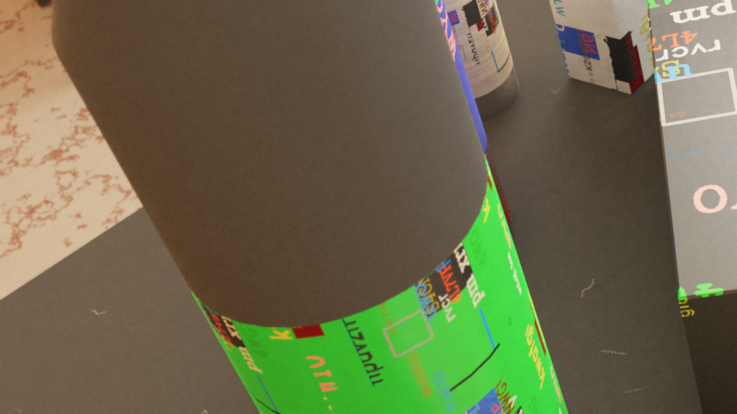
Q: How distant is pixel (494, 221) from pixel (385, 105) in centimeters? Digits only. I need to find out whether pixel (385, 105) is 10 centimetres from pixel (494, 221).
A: 6.4
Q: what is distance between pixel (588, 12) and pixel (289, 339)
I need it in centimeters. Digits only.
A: 30.9
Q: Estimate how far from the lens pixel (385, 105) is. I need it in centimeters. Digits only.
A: 27.6
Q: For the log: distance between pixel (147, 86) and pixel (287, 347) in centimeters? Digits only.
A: 8.4
